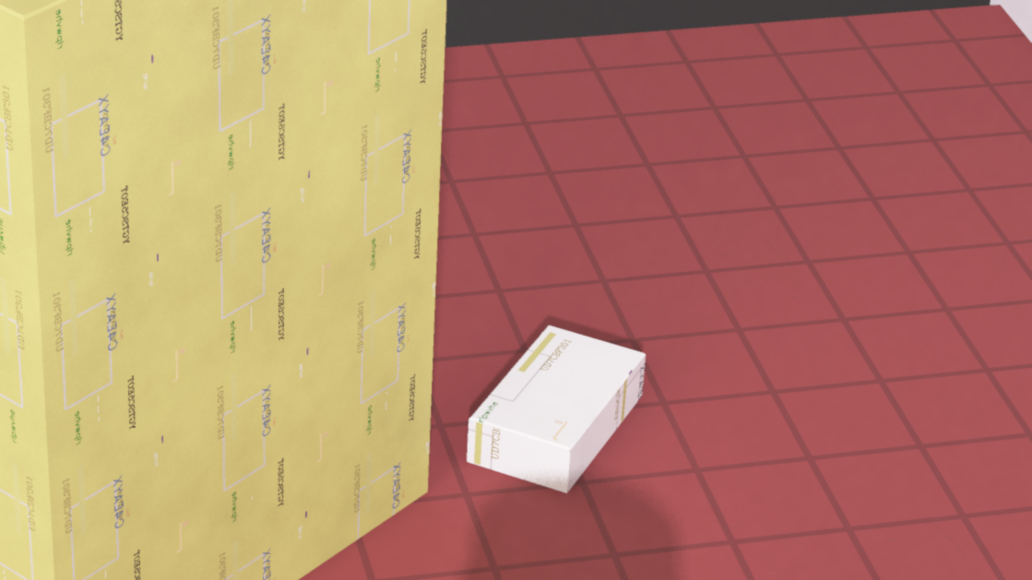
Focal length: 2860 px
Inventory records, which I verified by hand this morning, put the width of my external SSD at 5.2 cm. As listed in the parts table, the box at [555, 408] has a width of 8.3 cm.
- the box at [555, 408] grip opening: 8.3 cm
